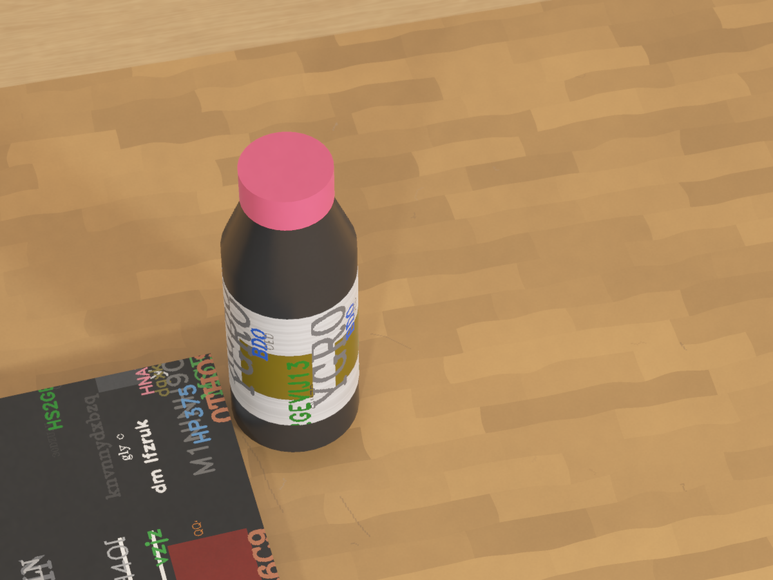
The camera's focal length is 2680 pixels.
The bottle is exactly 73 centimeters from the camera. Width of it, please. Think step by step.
Distance from the camera ~ 73.0 cm, as given
Edge pixels: (223, 293), (357, 290)
Span in pixels = sqrt((357 - 223)**2 + (293 - 290)**2) = 134 px
Physical span = distance from the camera * span in pixels / focal length = 73.0 * 134 / 2680 = 3.6 cm
